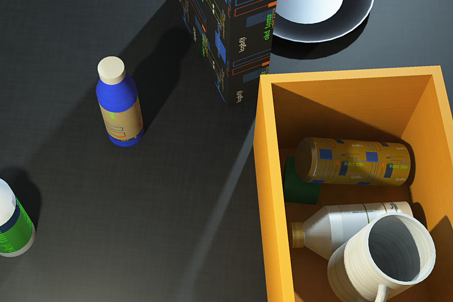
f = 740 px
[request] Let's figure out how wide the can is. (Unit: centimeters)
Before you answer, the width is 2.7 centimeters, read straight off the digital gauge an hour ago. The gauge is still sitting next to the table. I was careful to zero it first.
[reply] 2.7 centimeters
